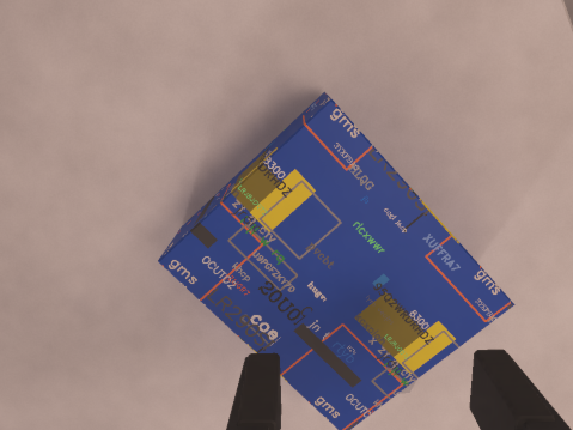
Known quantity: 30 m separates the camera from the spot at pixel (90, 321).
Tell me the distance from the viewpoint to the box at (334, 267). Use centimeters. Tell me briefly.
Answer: Approximately 23.4 cm.
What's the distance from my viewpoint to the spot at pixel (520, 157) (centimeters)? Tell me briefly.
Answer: That's 27.2 cm.
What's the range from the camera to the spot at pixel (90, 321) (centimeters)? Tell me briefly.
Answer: 30 m can't be right. It looks like about 30.4 cm.
